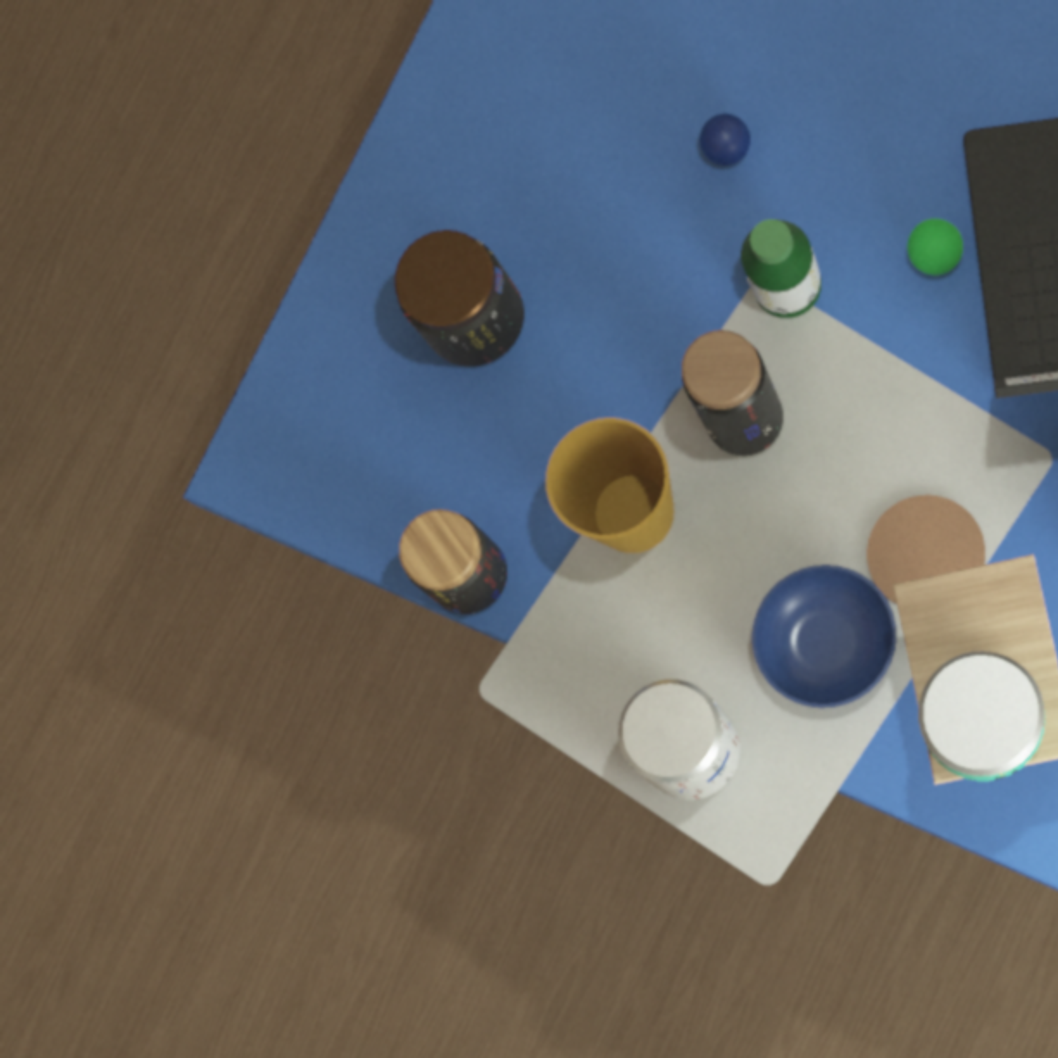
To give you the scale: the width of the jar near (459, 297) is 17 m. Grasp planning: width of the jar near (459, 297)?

It looks closer to 0.08 m, so I'd double-check that 17 m.

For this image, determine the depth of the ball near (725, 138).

~2.02 m

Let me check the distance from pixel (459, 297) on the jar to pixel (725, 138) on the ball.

~0.24 m

